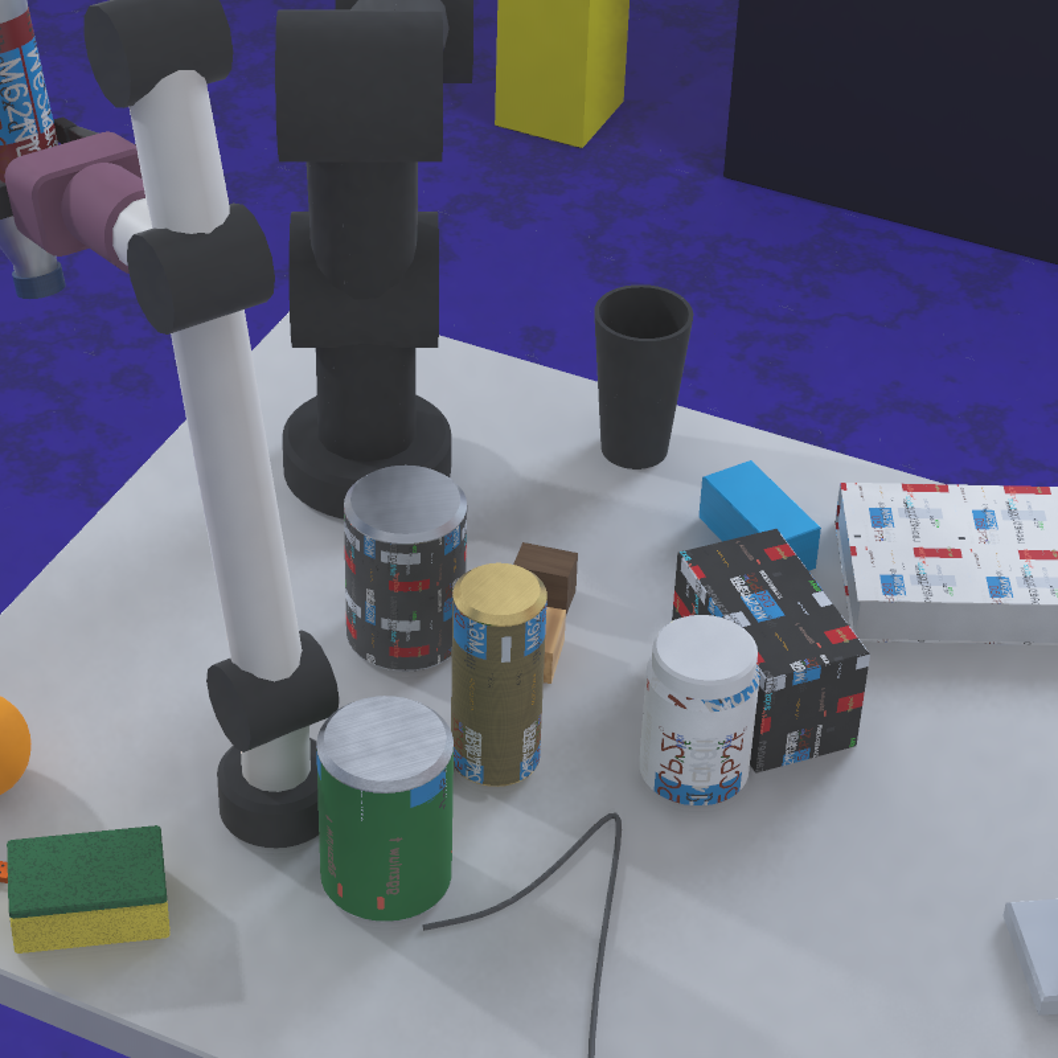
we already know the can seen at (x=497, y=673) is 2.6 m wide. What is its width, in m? Roughly 0.05 m. The 2.6 m figure must have the wrong number or unit.
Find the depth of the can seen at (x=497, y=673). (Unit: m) 1.48 m
